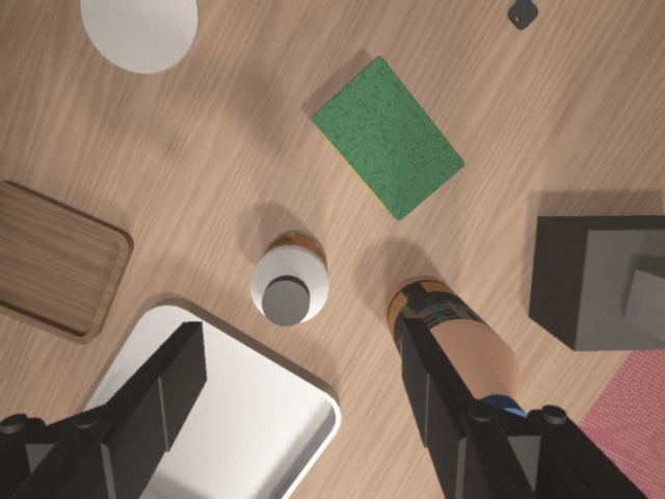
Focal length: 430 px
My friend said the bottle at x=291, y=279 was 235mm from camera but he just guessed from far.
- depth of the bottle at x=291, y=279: 269mm.
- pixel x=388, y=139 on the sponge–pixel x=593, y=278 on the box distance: 182mm.
